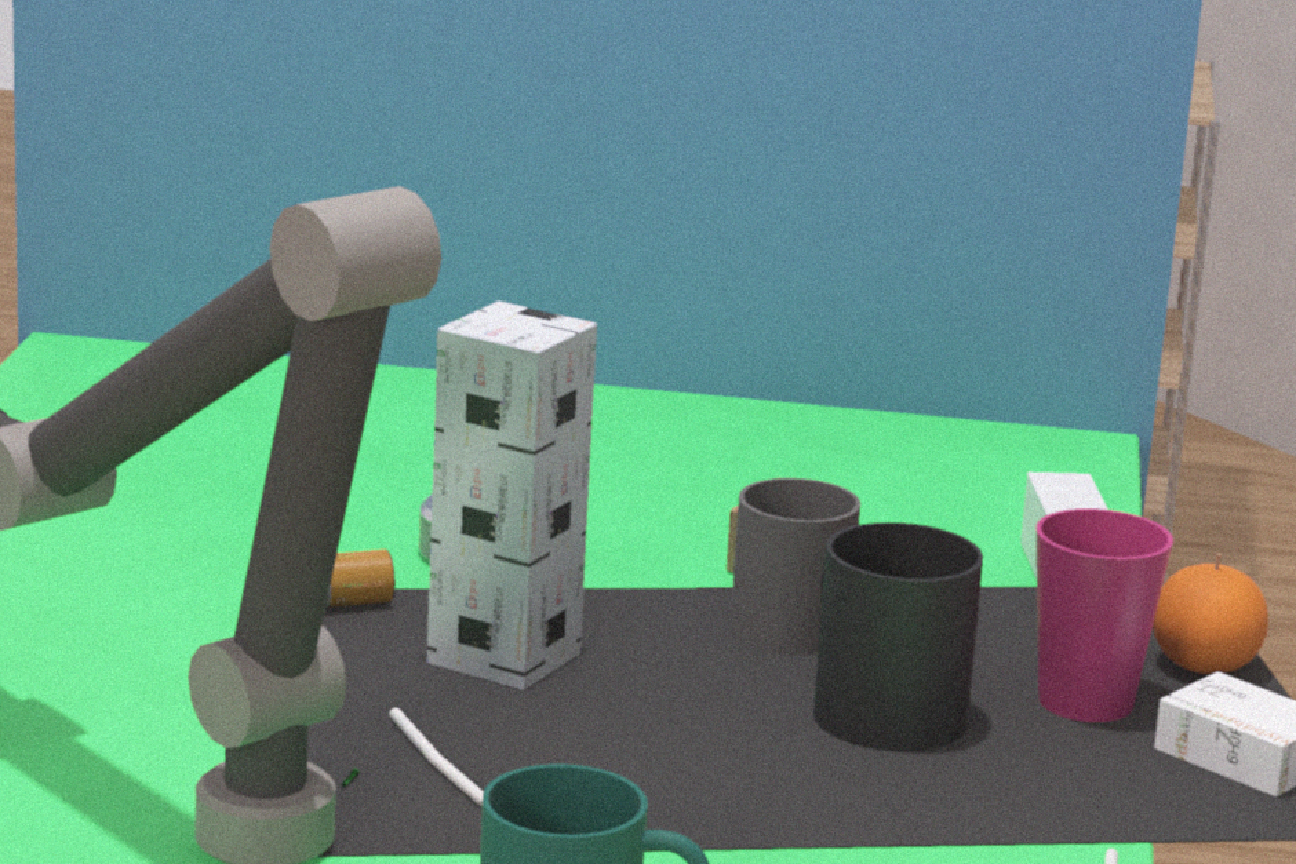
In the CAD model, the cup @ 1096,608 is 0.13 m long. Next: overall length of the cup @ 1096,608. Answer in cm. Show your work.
Actual size ≈ 13.0 cm (given)
There's nothing to calculate: the length is 13.0 cm.
